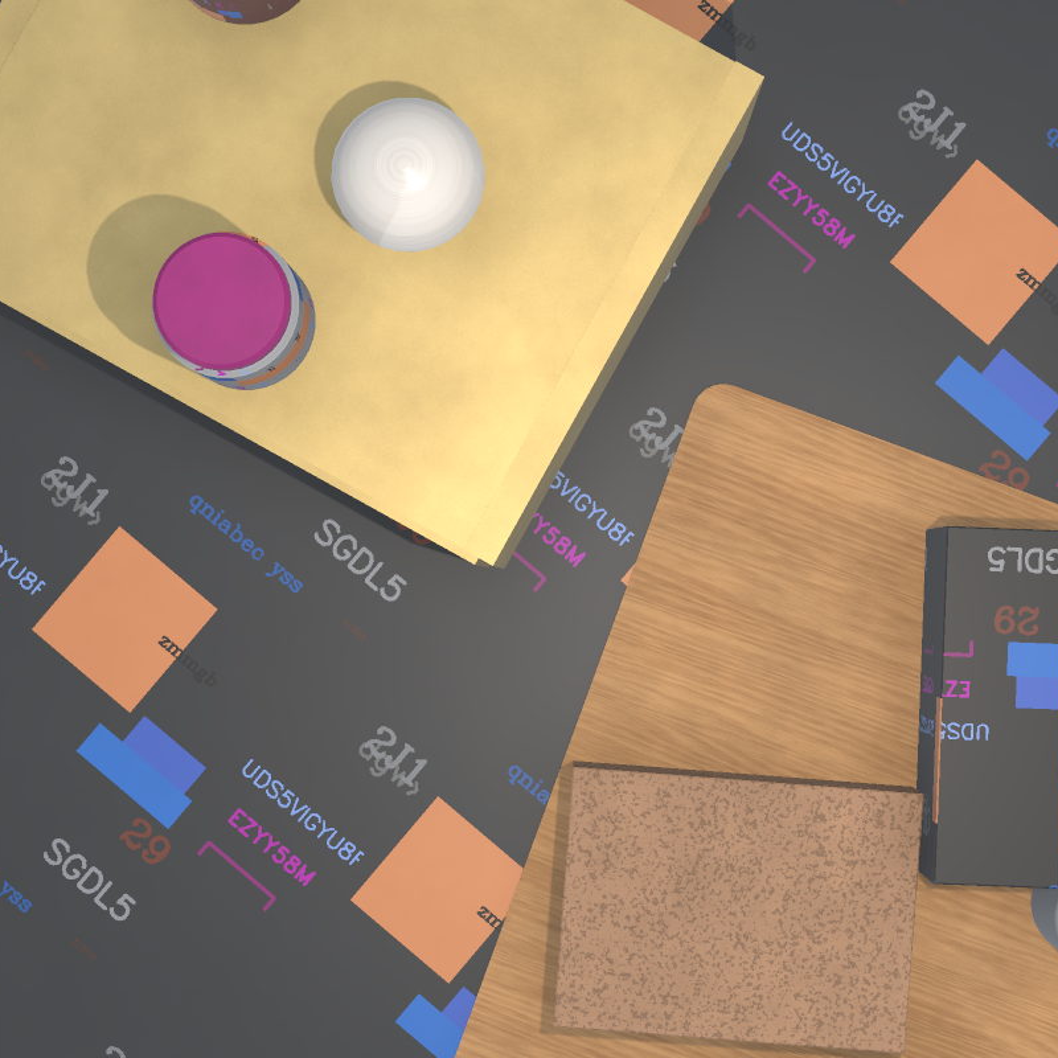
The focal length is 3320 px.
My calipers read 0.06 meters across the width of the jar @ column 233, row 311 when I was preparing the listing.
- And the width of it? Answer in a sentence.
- The stated value is 0.06 meters.
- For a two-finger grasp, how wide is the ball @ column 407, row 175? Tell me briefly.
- 0.06 meters
